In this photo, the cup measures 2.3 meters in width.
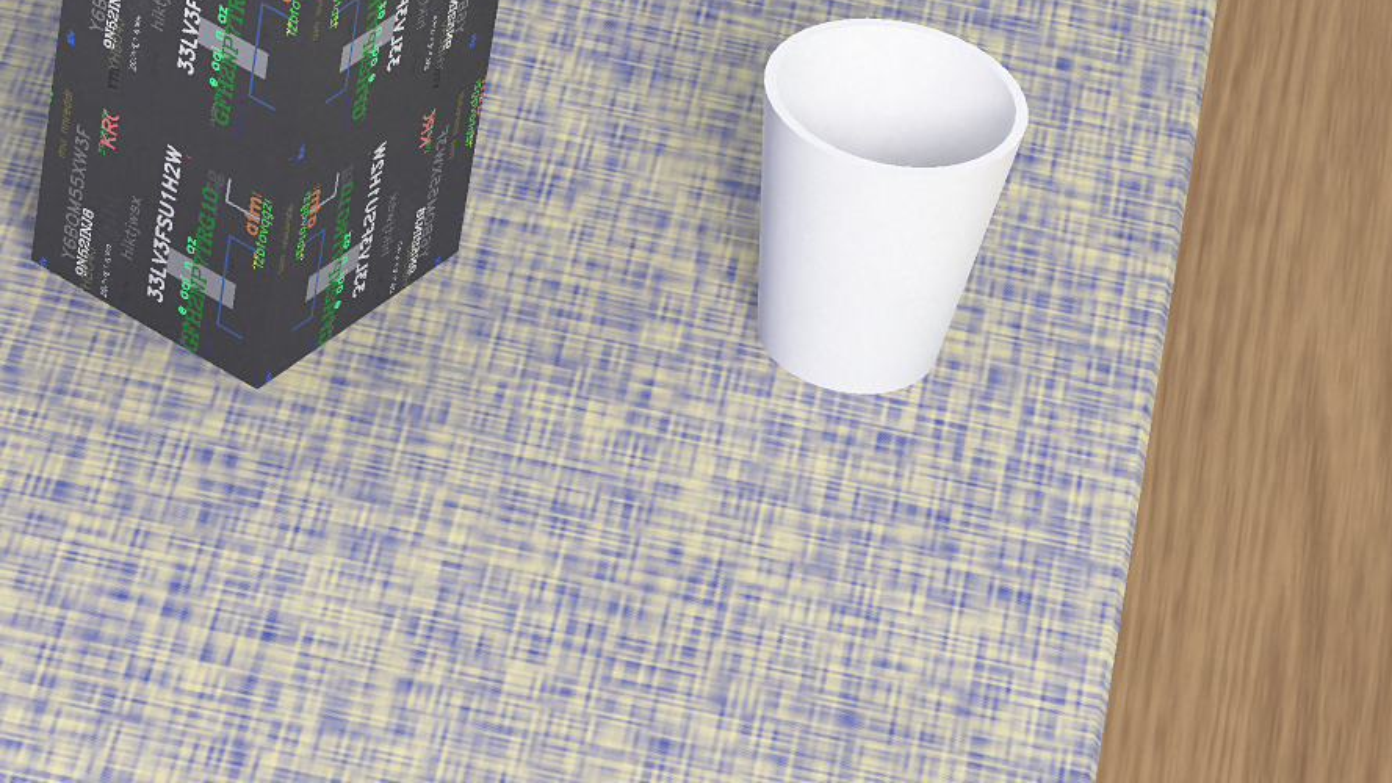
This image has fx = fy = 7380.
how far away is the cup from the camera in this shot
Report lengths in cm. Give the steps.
2.3 meters can't be right, so I'll go by the picture.
Real size: about 5.7 cm
Opposite edges: (762, 163), (979, 246)
Apparent size = sqrt((979 - 762)^2 + (246 - 163)^2) = 232 px
Distance from the camera = focal length * real size / apparent size = 7380 * 5.7 / 232 = 181.3 cm
